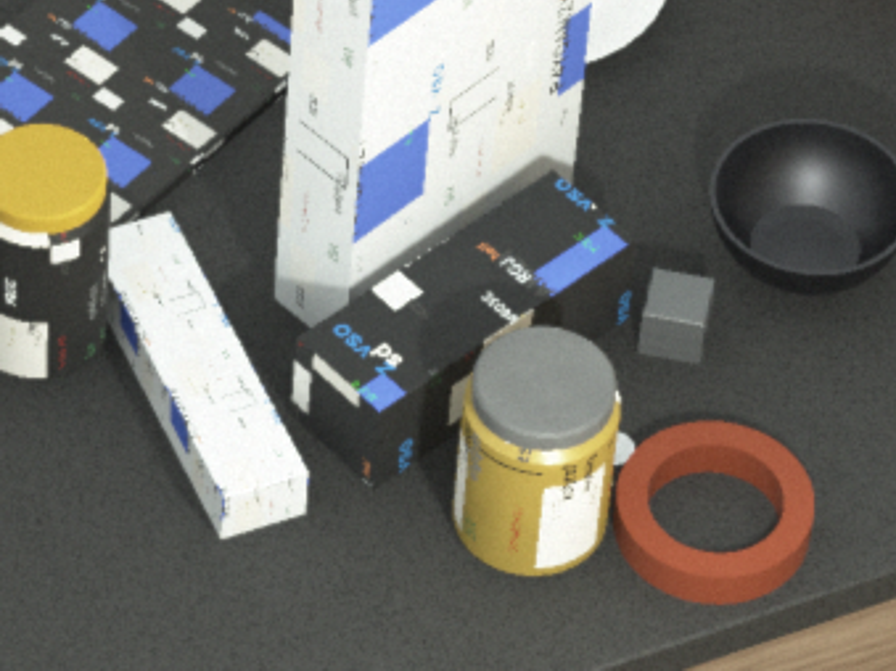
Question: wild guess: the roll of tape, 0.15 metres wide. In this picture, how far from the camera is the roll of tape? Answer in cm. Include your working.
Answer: True size ≈ 10.6 cm
Edge pixels: (618, 499), (809, 526)
Apparent size = √((809 - 618)² + (526 - 499)²) = 193 px
Focal length ≈ 7080 px
Distance = focal length · true size / apparent size = 7080 · 10.6 / 193 = 388.8 cm
